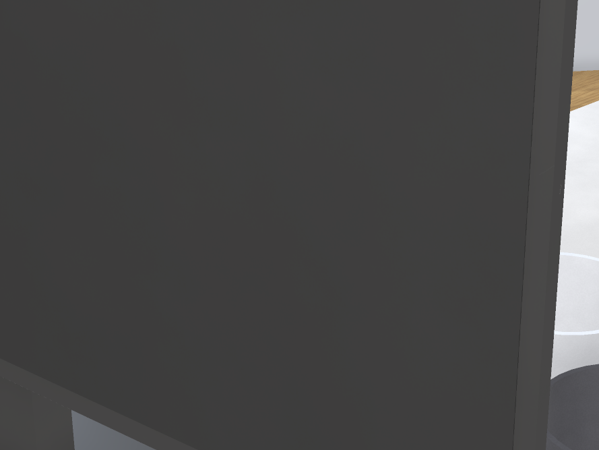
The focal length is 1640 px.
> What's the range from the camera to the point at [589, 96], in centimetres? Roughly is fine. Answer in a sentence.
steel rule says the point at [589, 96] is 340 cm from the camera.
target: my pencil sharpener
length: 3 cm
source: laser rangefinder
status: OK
You said it's 340 cm.
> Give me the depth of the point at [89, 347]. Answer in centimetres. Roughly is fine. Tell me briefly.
73 cm from the camera.
